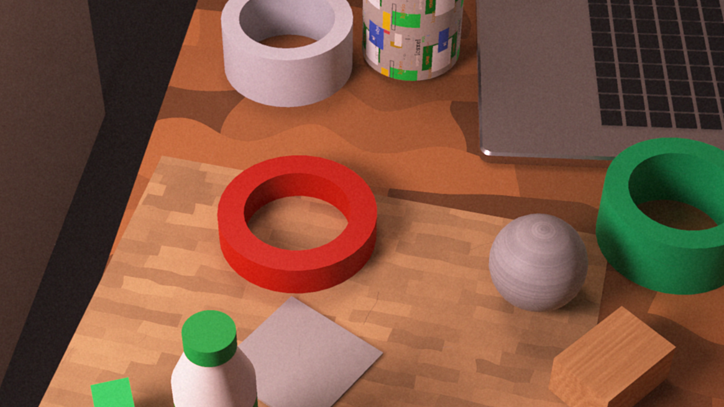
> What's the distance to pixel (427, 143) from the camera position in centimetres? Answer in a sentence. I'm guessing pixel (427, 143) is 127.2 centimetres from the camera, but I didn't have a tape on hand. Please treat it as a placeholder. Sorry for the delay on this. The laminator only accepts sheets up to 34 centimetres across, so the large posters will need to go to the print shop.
Seen from the camera, pixel (427, 143) lies at a depth of 108.3 centimetres.
